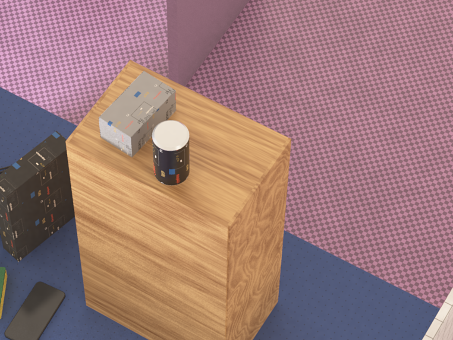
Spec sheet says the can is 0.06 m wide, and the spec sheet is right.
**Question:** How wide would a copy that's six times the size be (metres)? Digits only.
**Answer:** 0.36

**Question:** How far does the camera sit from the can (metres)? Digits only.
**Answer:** 2.61

